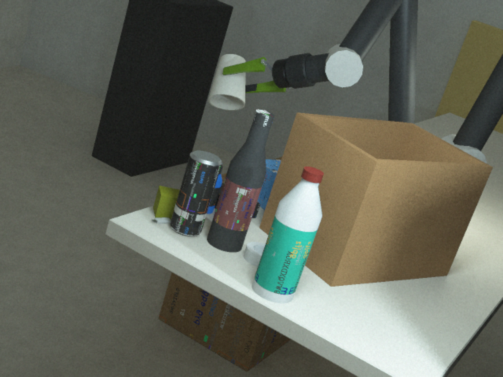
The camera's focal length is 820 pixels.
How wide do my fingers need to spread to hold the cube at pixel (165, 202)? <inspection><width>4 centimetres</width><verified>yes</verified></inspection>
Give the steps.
Real size ≈ 4.0 cm (from the question)
No estimate is needed, so the answer is 4.0 cm.
